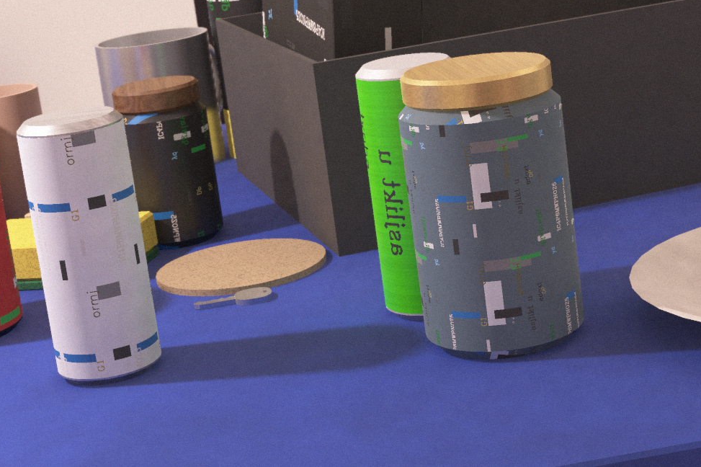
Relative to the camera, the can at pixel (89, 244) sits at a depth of 806 mm.
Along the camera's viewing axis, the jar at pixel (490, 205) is 766 mm out.
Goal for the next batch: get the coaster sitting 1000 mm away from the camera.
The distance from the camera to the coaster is 993 mm.
